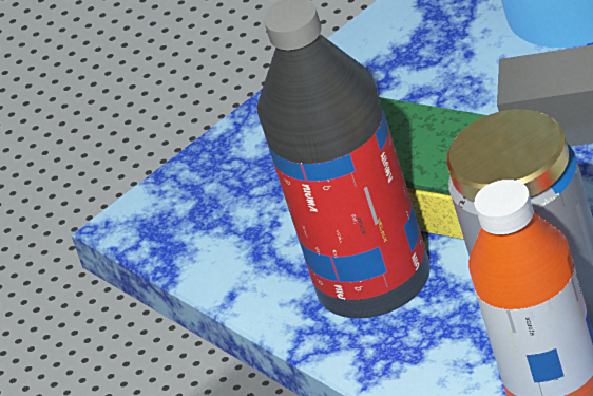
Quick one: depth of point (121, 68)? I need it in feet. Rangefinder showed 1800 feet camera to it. 1800 feet can't be right. It looks like about 14.6 feet.
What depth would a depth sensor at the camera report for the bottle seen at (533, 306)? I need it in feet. 9.3 feet.
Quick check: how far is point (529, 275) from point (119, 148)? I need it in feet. 5.1 feet.
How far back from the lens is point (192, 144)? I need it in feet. 10.4 feet.
